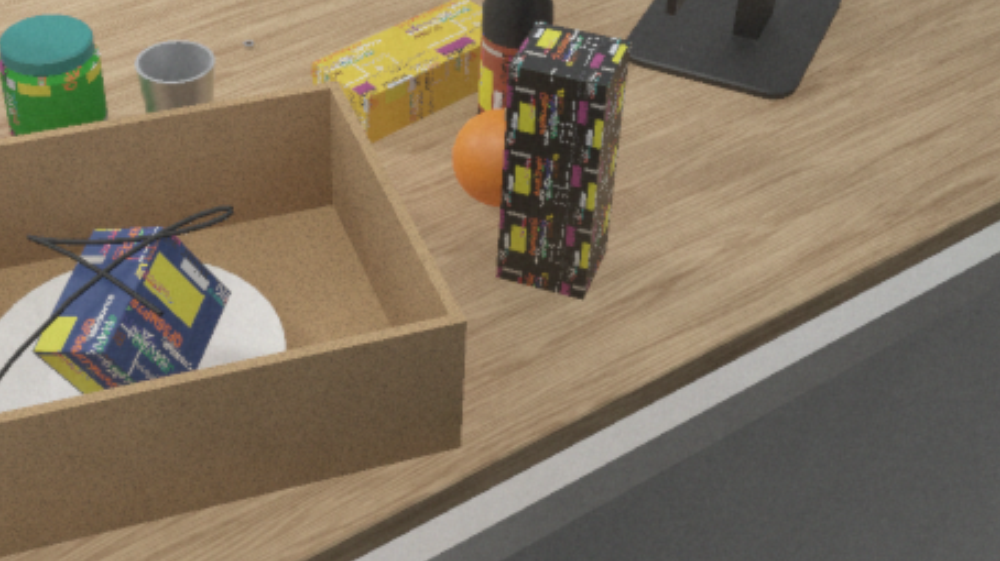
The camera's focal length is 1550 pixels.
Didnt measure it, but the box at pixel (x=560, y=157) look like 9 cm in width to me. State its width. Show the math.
Distance ~ 115.1 cm
Edge pixels: (505, 154), (615, 167)
Apparent size = sqrt((615 - 505)**2 + (167 - 154)**2) = 111 px
Physical size = distance * apparent size / focal length = 115.1 * 111 / 1550 = 8.2 cm
